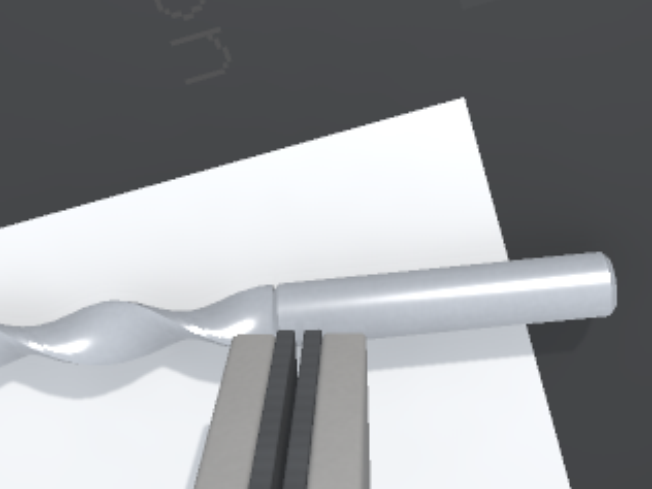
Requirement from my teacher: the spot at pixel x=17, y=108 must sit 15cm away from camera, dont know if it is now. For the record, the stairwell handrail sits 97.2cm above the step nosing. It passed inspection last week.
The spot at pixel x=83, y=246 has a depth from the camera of 12.3cm.
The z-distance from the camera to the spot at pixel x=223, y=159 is 11.7cm.
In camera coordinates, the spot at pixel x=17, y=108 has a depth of 11.4cm.
